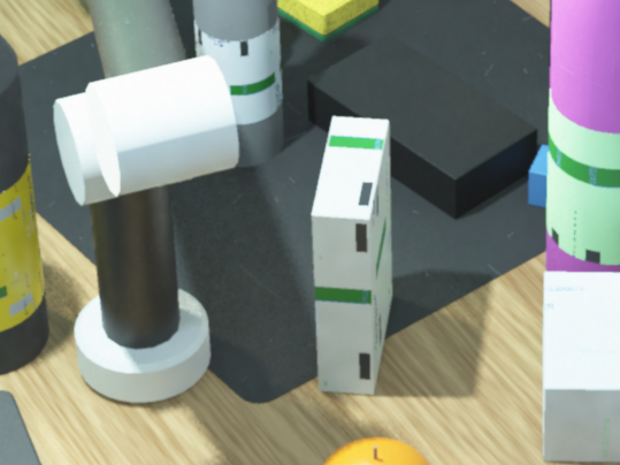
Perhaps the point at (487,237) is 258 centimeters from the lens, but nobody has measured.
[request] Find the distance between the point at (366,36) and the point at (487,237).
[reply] 25 centimeters
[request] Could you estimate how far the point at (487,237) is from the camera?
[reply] 225 centimeters
